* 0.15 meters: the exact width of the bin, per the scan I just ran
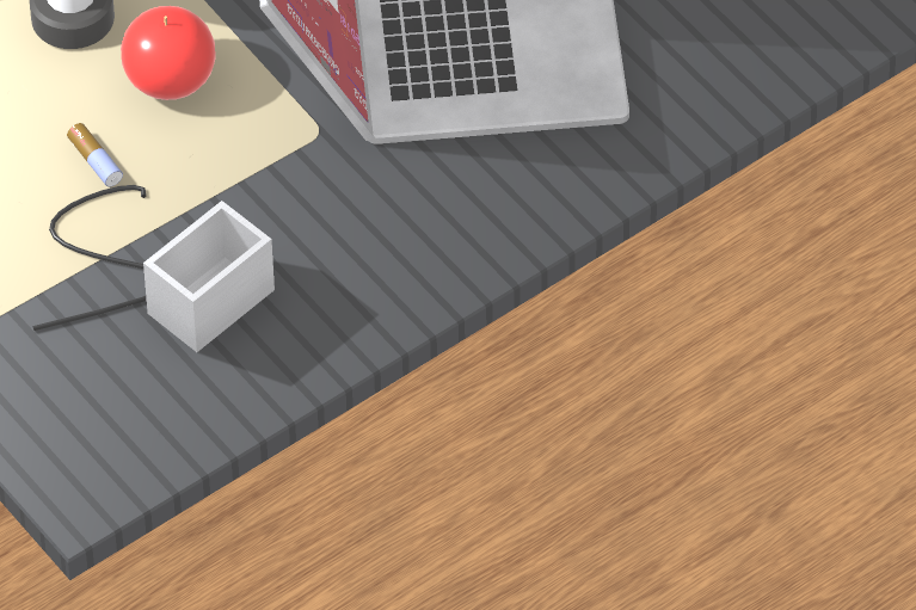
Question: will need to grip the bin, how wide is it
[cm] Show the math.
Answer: True span = 15.0 cm (as stated)
No estimate is needed, so the answer is 15.0 cm.
